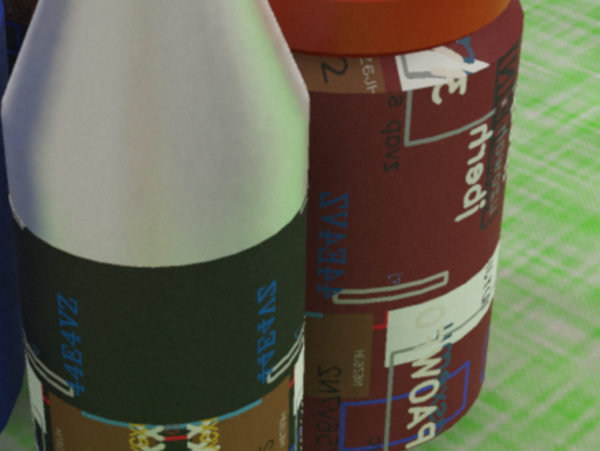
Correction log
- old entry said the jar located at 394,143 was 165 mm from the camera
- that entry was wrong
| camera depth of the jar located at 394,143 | 306 mm |
